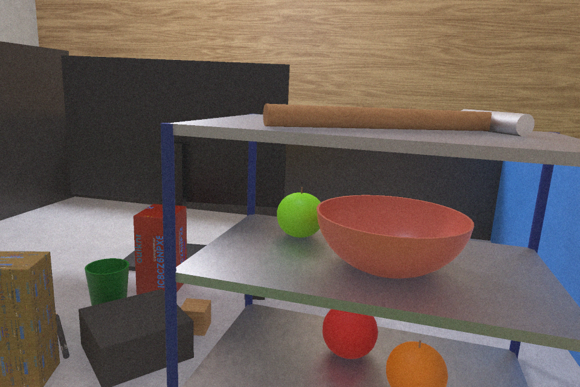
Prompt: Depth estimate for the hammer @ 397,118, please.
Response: 0.51 m

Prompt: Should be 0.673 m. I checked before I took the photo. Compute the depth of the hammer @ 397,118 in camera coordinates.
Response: 0.673 m

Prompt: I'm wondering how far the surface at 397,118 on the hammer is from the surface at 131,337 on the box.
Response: 0.6 m

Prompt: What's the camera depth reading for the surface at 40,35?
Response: 4.376 m

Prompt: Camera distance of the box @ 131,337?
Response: 0.782 m

